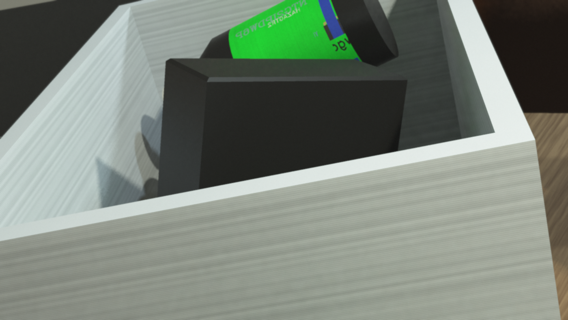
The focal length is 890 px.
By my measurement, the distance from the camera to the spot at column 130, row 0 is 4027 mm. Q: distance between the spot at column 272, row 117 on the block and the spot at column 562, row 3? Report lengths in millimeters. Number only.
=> 1160
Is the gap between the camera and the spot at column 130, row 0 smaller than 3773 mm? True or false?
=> False
